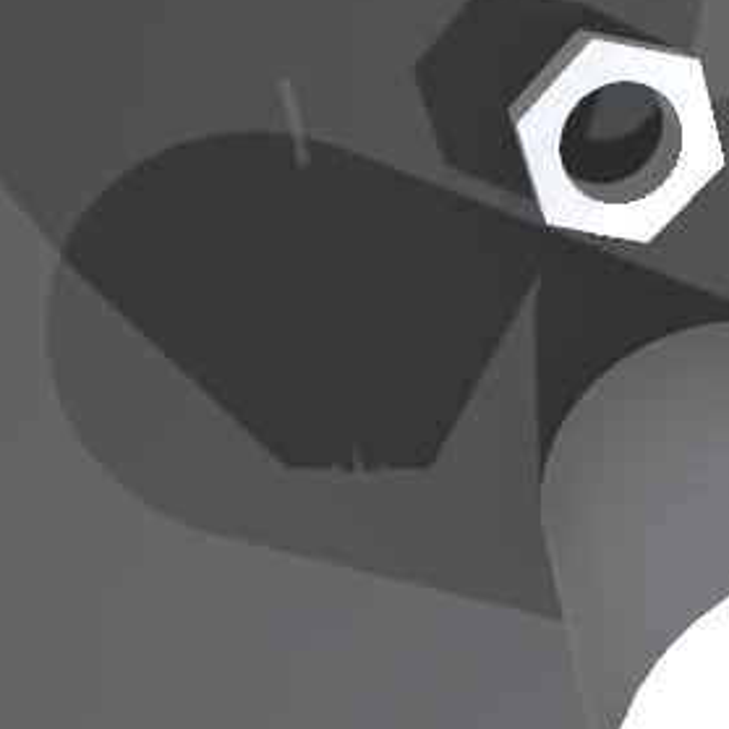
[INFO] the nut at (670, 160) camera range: 0.131 m
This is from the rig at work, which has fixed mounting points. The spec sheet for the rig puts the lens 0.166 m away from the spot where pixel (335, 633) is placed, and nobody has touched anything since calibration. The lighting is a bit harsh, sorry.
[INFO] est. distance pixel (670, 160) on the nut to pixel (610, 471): 0.035 m
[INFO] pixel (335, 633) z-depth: 0.166 m
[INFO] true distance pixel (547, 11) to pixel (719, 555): 0.065 m
